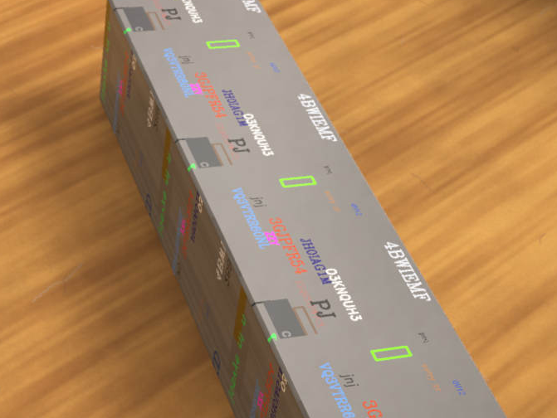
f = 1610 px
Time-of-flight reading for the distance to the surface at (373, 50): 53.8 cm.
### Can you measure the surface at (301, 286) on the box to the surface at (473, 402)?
5.1 cm

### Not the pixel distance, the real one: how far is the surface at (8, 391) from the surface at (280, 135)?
9.8 cm

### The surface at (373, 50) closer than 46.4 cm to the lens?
no

